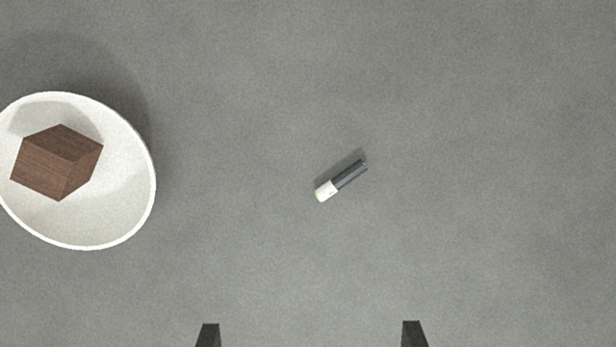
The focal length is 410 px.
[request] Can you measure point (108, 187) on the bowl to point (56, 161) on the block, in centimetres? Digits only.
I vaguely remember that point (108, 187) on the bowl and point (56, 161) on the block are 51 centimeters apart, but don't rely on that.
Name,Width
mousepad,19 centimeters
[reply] 6
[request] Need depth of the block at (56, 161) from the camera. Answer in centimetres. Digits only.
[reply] 26
